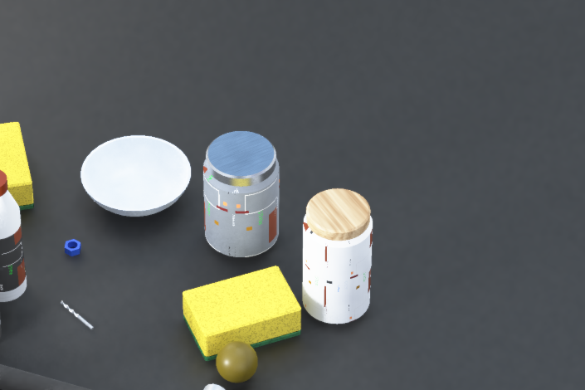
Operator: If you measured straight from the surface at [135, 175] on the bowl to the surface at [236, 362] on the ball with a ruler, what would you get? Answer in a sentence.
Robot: The Euclidean distance from the surface at [135, 175] on the bowl to the surface at [236, 362] on the ball measures 0.33 metres.
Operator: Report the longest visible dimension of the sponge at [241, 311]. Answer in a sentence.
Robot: The span of the sponge at [241, 311] along its longest direction is 0.12 metres.
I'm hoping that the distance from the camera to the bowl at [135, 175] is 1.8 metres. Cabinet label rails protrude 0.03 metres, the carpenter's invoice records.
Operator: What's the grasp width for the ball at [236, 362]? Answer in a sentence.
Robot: Edge to edge, the ball at [236, 362] spans 0.04 metres.
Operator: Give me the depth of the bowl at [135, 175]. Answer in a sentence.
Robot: The range from the camera to the bowl at [135, 175] is 2.91 metres.
